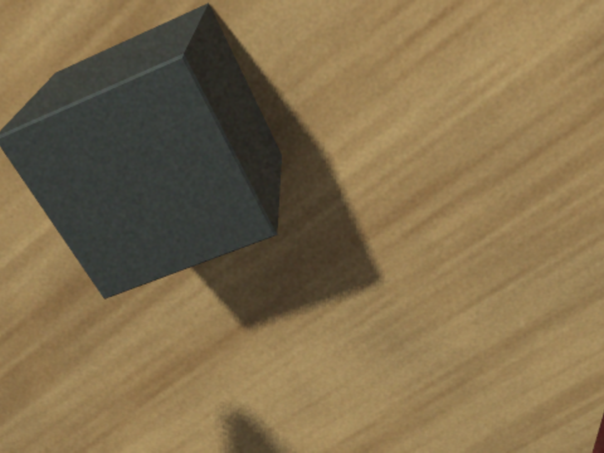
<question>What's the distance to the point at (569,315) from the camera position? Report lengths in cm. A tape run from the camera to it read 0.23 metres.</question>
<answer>23 centimetres</answer>
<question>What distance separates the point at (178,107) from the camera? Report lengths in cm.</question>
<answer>14.8 centimetres</answer>
